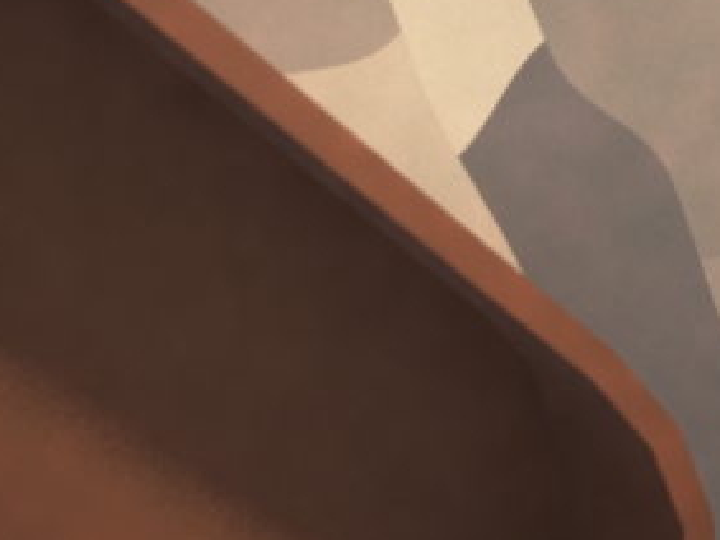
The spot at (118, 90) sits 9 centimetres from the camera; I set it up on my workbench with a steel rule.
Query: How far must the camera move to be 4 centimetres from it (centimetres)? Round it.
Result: It works out to 5 centimetres.
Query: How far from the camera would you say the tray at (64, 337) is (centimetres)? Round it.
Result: The depth is 9 centimetres.
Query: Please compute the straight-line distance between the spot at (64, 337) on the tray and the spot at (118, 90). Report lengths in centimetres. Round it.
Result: I get 3 centimetres.
